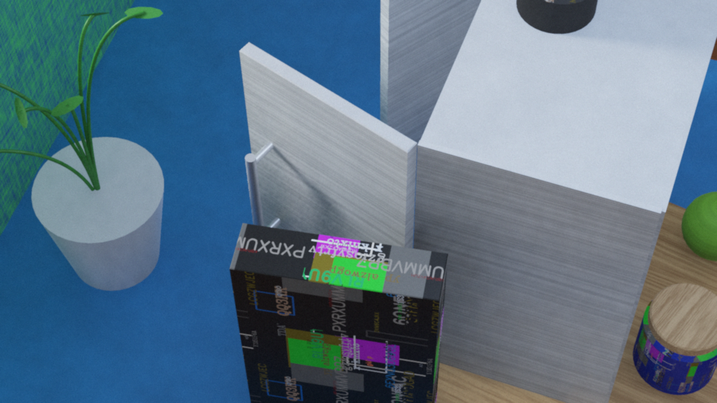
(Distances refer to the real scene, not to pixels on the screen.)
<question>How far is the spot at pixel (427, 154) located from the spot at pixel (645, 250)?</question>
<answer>approximately 210 millimetres</answer>
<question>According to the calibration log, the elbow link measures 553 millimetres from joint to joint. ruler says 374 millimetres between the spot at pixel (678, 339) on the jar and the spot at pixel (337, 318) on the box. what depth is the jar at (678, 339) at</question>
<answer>approximately 1394 millimetres</answer>
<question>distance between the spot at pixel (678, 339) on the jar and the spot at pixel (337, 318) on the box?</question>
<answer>374 millimetres</answer>
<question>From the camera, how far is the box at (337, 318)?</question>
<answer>approximately 1261 millimetres</answer>
